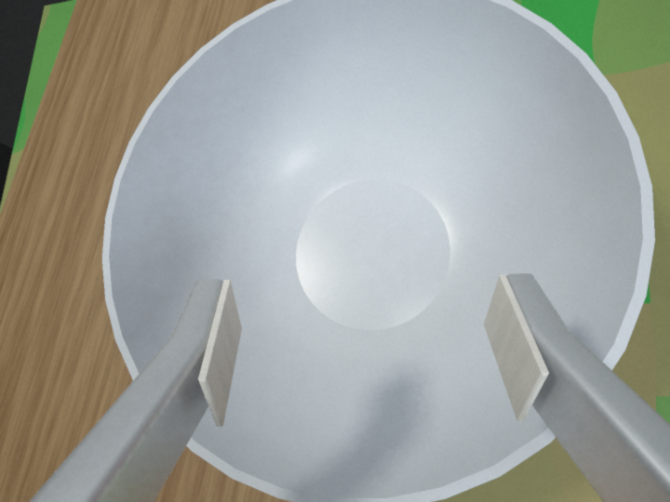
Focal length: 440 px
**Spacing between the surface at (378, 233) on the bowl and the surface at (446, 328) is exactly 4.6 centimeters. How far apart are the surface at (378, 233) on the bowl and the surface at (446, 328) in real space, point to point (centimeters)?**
4.6 centimeters

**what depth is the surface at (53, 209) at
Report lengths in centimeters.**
~22.5 centimeters

